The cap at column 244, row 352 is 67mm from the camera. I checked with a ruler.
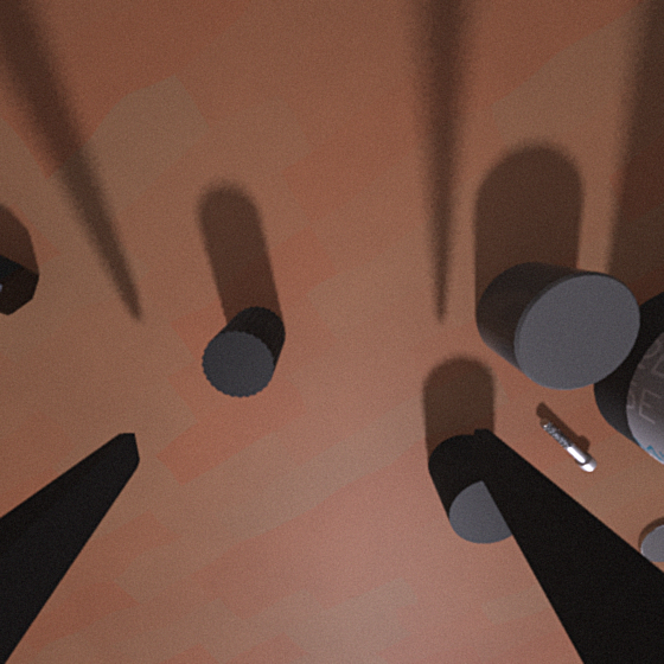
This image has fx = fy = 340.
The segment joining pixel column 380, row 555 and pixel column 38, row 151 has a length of 142mm.
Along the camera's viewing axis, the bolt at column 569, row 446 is 96mm out.
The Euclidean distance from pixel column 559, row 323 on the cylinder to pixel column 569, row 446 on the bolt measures 49mm.
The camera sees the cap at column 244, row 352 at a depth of 67mm.
